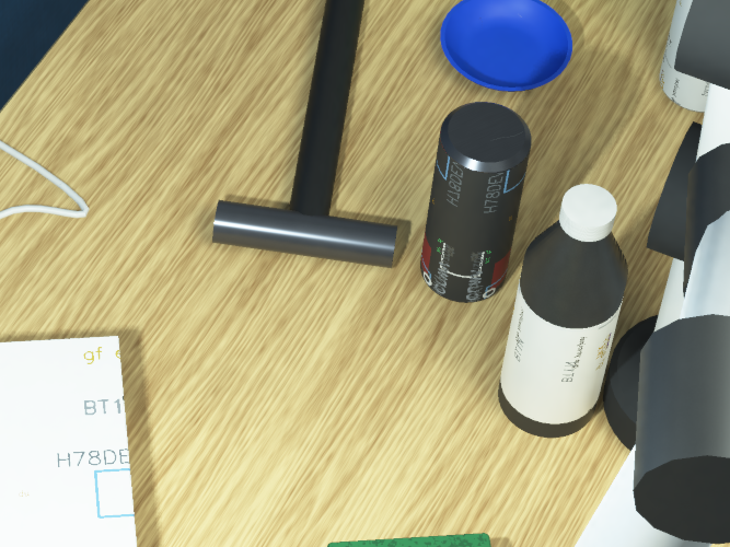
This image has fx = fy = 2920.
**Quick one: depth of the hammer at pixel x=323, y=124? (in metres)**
1.82 m

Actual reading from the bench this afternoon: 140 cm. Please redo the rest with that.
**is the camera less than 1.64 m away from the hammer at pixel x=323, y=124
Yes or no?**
Yes

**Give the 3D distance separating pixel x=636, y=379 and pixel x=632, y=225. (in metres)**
0.11 m

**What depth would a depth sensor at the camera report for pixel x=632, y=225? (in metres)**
1.4 m

